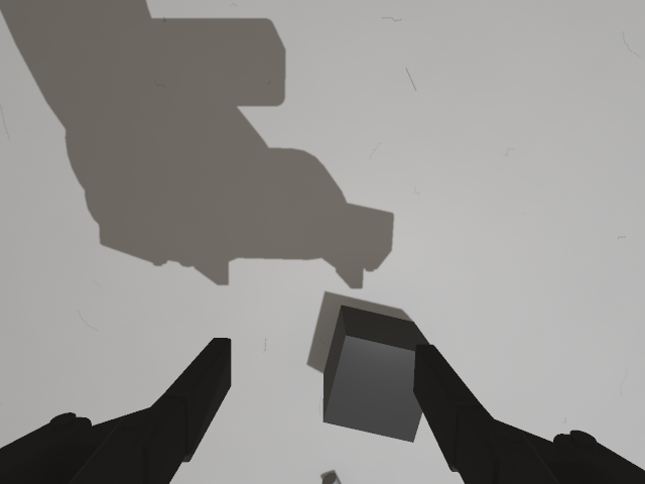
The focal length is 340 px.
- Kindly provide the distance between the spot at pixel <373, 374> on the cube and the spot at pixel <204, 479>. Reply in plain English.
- From the spot at pixel <373, 374> on the cube to the spot at pixel <204, 479> it is 15.4 centimetres.
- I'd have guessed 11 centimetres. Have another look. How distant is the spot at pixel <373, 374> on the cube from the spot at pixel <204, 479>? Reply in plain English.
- Going straight from the spot at pixel <373, 374> on the cube to the spot at pixel <204, 479> covers 15.4 centimetres.
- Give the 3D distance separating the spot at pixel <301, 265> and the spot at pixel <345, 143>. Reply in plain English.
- As the crow flies, the spot at pixel <301, 265> to the spot at pixel <345, 143> is 7.8 centimetres.
